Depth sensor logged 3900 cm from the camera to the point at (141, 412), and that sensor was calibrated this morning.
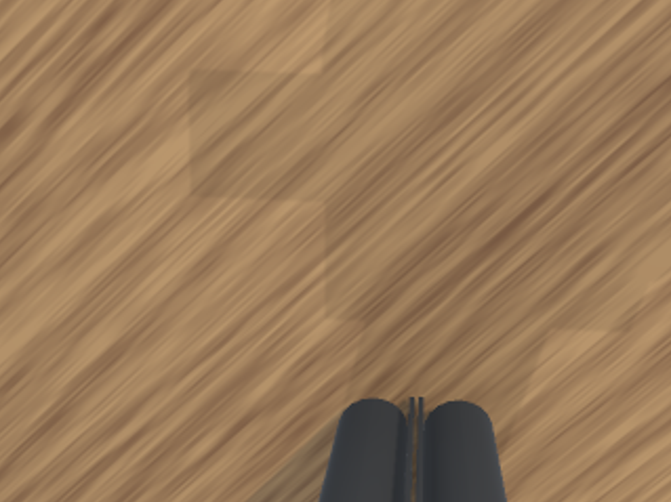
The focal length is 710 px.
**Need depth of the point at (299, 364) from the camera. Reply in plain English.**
Around 12.8 cm.

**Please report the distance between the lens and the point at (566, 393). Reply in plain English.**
Somewhere near 12.2 cm.

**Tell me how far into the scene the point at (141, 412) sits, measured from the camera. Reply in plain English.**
Roughly 13.4 cm. The 3900 cm figure must have the wrong number or unit.

